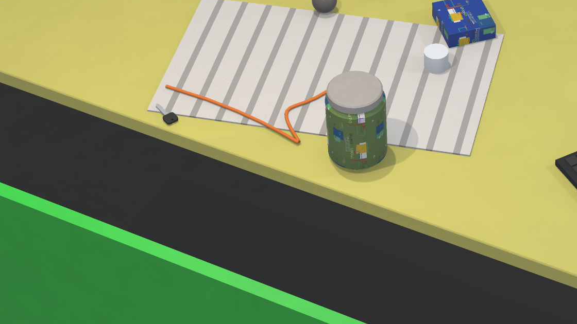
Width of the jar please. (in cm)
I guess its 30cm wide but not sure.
8 cm

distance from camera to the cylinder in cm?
256 cm

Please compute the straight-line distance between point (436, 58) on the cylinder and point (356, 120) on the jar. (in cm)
25 cm

